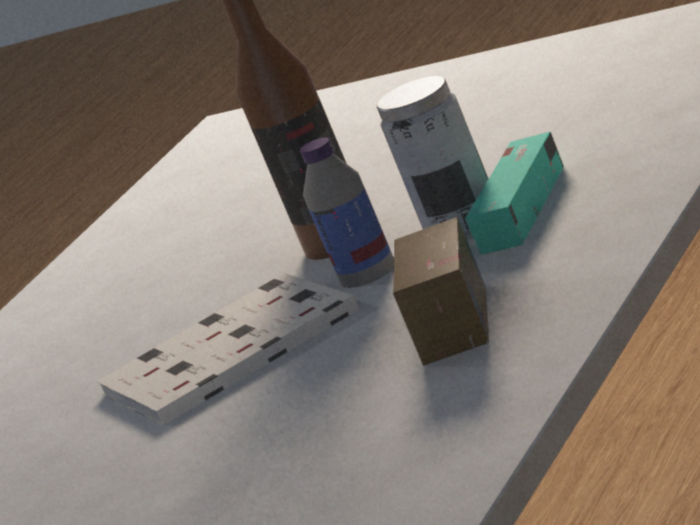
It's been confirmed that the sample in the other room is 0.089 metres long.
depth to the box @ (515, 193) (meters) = 2.34
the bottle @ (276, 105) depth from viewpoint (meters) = 2.44
